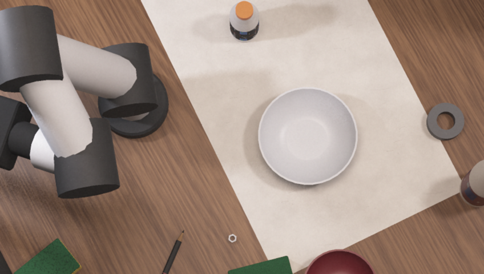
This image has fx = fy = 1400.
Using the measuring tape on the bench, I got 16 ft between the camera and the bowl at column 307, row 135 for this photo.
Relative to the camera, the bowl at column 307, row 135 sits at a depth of 16 ft.
